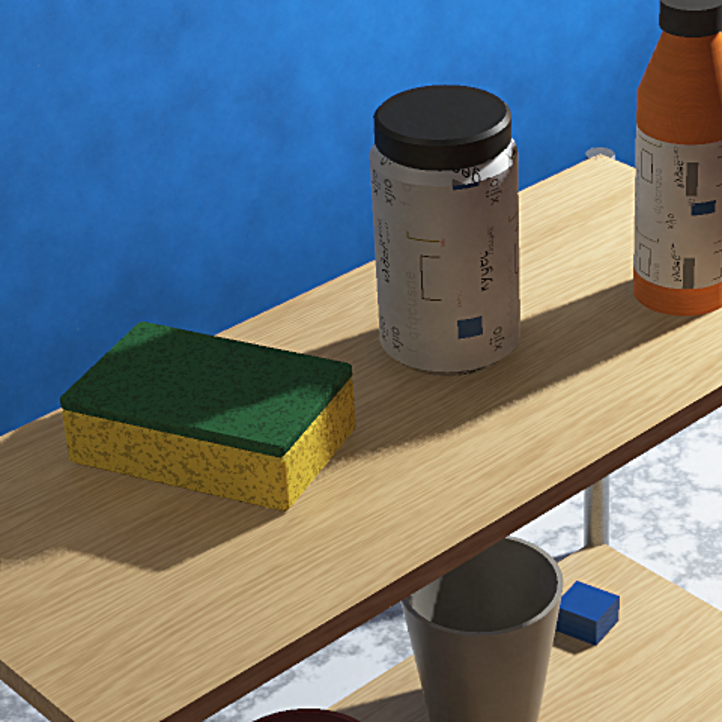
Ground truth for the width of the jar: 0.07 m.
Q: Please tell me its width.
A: 0.07 m
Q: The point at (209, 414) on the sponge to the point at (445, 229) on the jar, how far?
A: 0.14 m
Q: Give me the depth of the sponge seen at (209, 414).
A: 0.92 m
